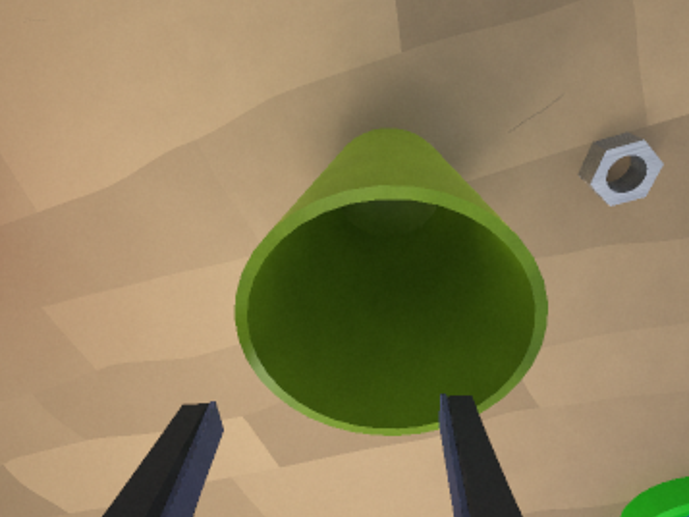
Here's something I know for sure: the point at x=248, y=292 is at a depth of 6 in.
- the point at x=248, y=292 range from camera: 6 in
